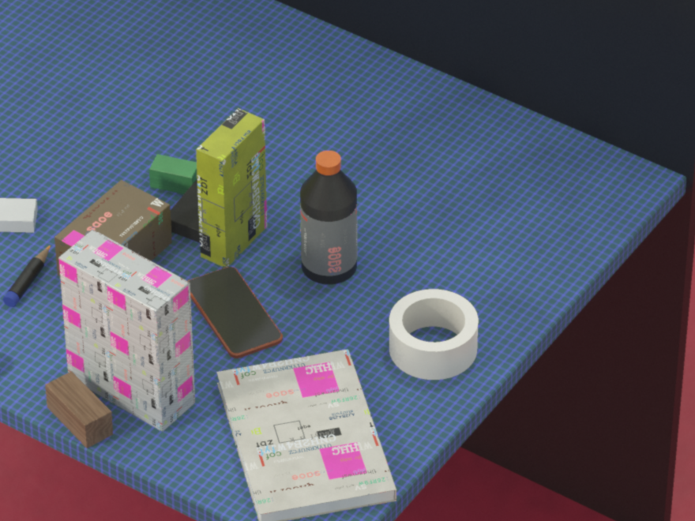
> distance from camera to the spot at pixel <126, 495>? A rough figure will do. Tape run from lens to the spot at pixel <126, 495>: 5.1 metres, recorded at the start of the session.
5.1 metres.
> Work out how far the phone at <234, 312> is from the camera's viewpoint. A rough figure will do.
4.4 metres.
